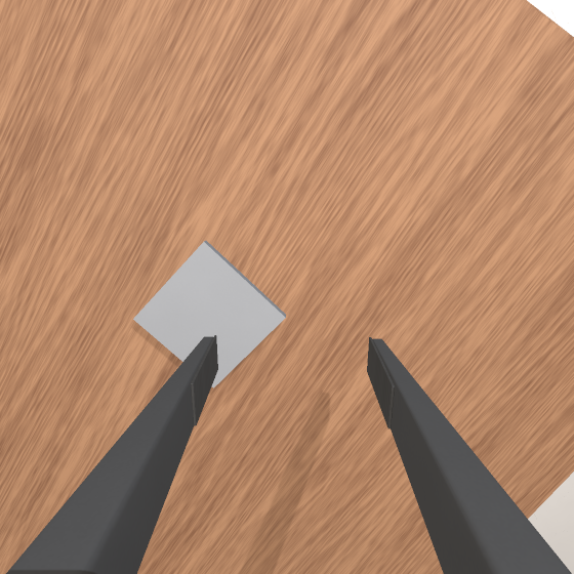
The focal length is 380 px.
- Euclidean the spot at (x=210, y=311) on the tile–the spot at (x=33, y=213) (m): 0.09
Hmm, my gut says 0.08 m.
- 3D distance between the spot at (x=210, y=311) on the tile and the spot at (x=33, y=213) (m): 0.09
